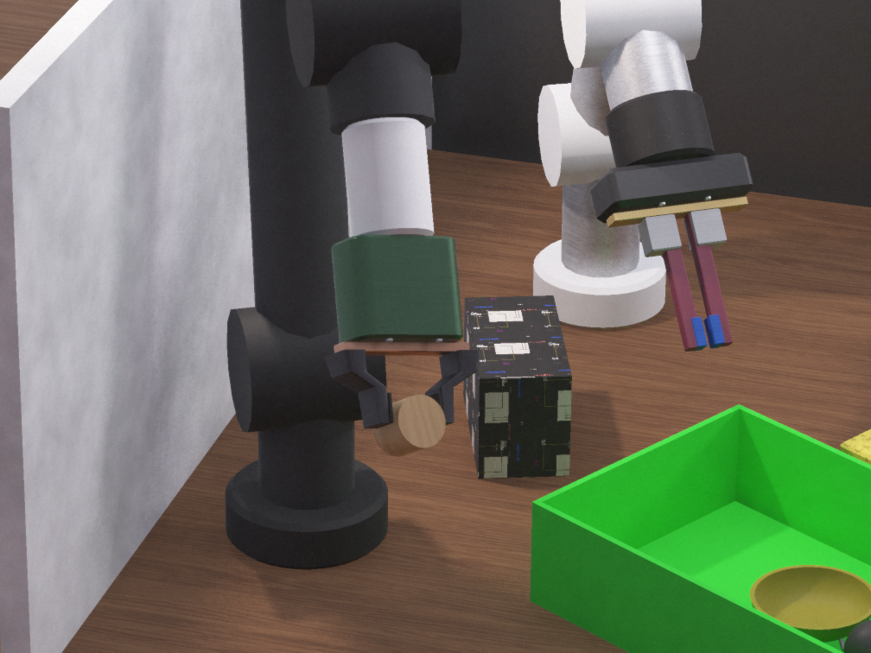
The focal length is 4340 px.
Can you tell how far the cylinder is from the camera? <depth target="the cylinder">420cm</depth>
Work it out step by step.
Distance = 420.0 cm, as given
There's nothing to calculate: the depth is 420.0 cm.
